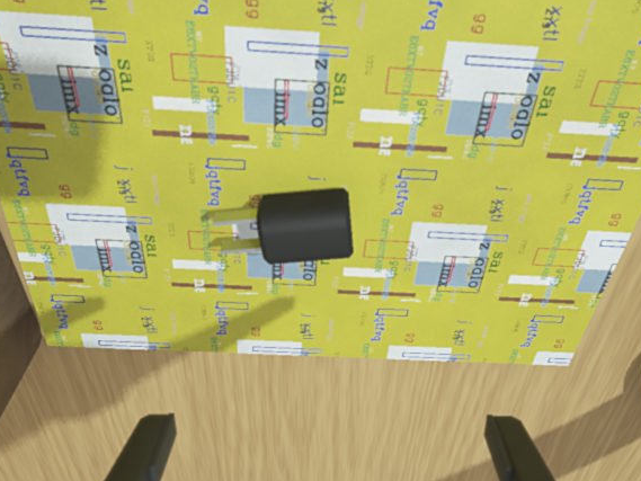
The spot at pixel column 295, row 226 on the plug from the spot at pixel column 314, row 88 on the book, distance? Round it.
approximately 5 cm
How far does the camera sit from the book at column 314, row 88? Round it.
approximately 18 cm
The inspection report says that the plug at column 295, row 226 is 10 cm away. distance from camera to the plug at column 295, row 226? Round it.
10 cm
